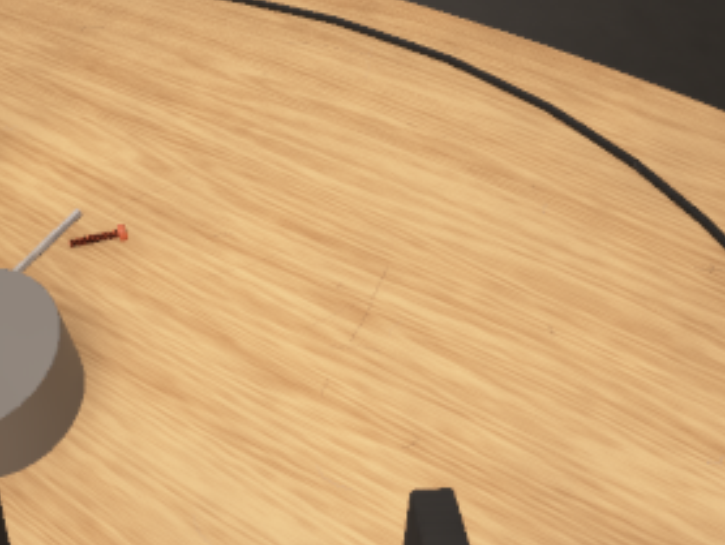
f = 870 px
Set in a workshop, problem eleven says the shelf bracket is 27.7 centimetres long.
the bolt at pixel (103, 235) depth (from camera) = 27.7 centimetres
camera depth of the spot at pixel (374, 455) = 22.9 centimetres
